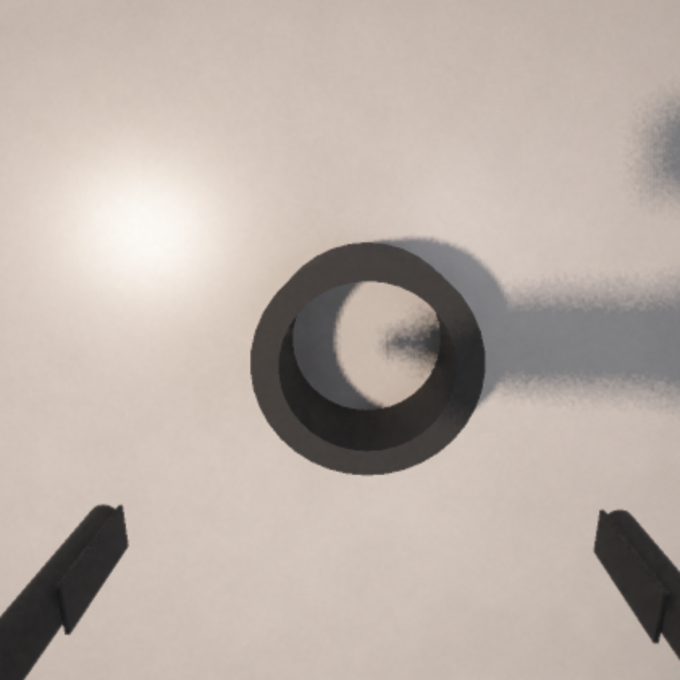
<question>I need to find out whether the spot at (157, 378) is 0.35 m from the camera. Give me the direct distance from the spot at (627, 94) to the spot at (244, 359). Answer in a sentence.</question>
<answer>The direct distance between the spot at (627, 94) and the spot at (244, 359) works out to 0.219 m.</answer>
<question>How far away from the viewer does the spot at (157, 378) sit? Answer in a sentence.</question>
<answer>The range from the camera to the spot at (157, 378) is 0.277 m.</answer>
